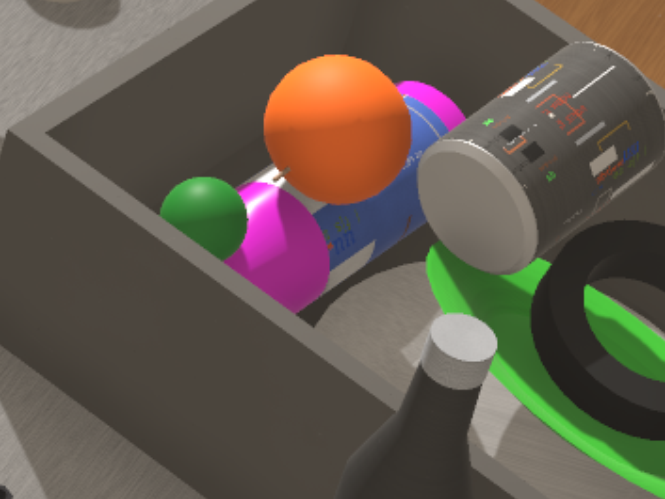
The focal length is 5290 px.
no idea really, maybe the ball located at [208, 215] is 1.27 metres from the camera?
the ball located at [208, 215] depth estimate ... 2.52 metres
